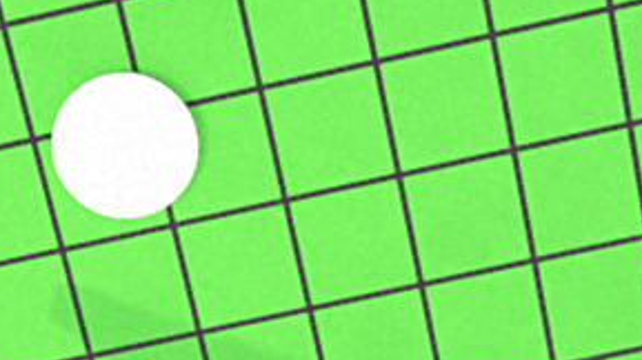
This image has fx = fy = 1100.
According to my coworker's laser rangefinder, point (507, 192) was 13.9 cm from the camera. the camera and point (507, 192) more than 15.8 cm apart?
no

